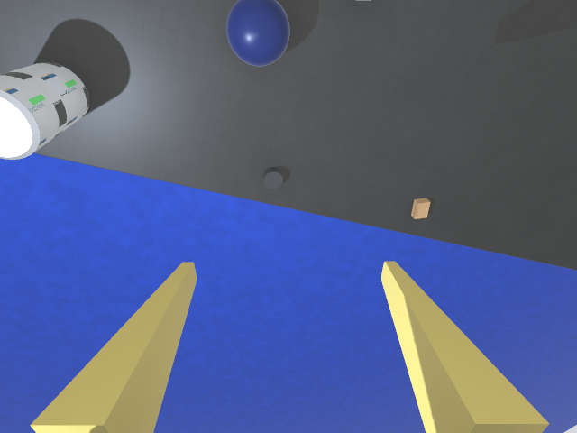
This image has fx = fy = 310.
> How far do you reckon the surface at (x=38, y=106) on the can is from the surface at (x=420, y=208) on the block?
approx. 51.4 cm
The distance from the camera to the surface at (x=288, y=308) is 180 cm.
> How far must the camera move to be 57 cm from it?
123 cm
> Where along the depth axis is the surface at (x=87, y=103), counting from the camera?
approx. 37.2 cm
